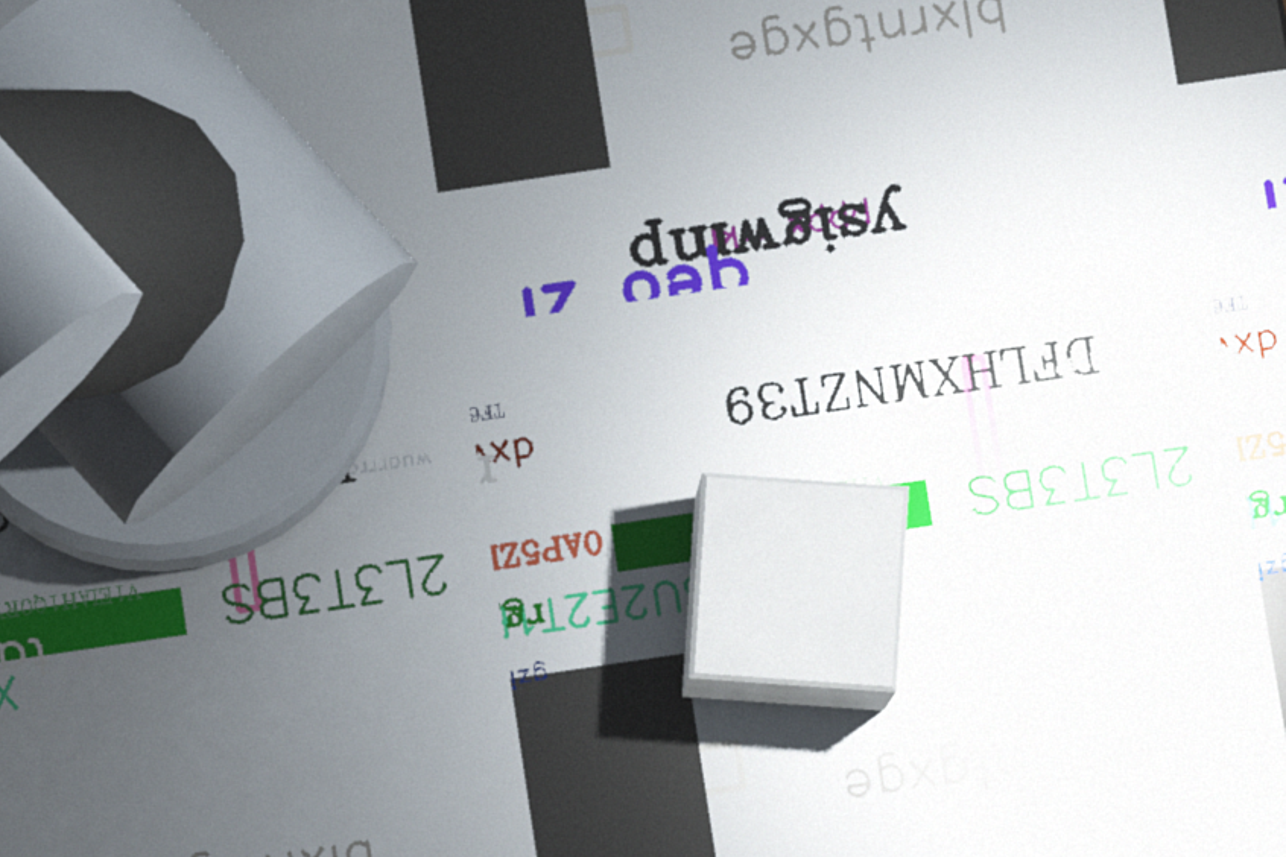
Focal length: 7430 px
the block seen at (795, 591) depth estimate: 202 cm
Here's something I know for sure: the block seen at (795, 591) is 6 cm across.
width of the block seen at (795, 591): 6 cm
